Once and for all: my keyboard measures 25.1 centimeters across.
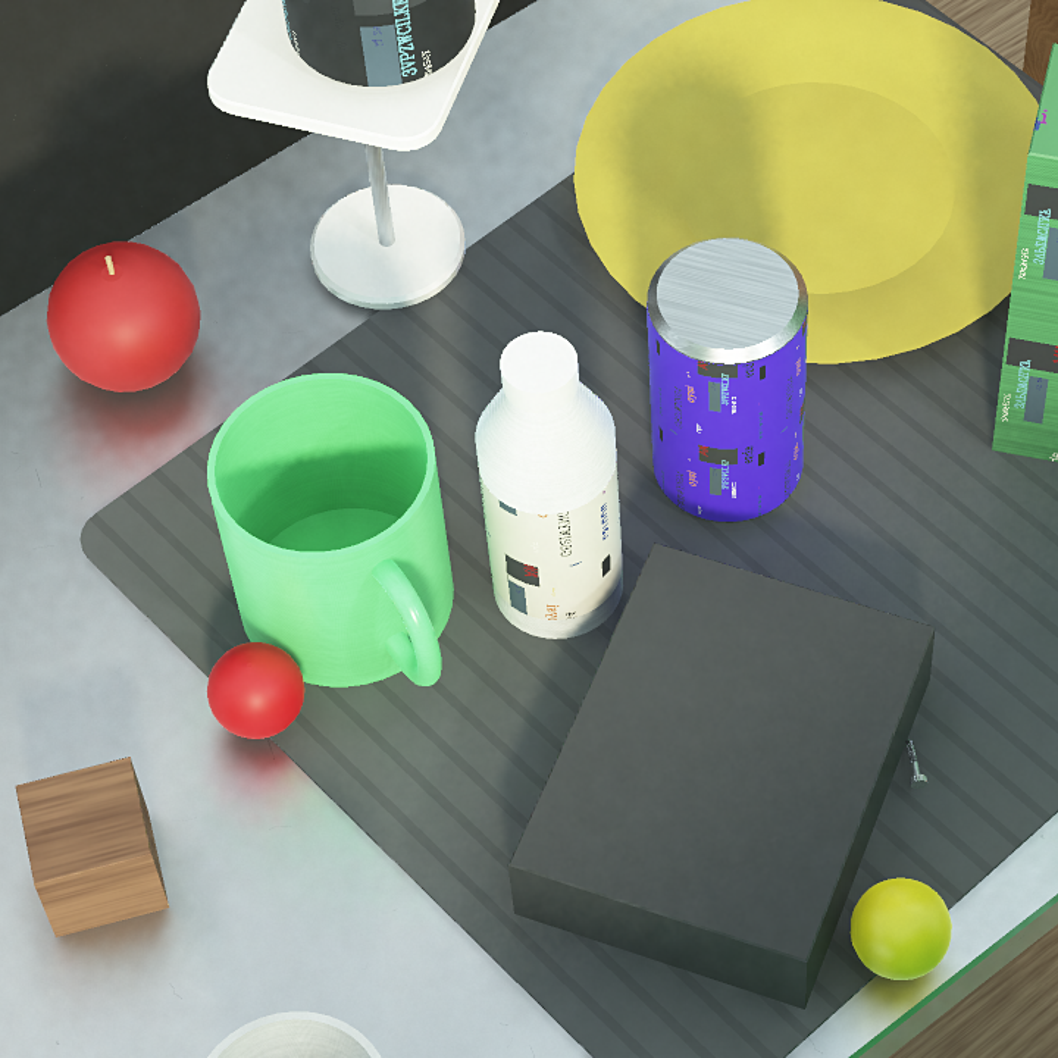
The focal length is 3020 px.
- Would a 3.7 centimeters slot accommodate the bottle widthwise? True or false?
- false
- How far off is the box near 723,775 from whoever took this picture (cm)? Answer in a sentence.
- The depth of the box near 723,775 is 119.5 centimeters.
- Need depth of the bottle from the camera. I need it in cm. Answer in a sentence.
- The bottle has a depth from the camera of 119.2 centimeters.
